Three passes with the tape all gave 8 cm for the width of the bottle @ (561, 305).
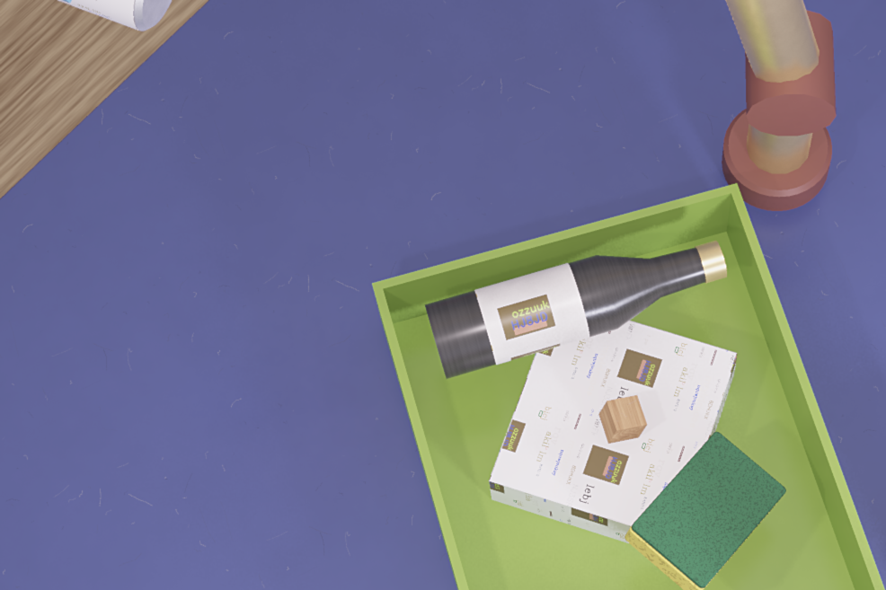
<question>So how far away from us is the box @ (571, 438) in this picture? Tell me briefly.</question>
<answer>It's 224 cm away.</answer>
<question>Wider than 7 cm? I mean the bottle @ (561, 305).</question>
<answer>Yes.</answer>
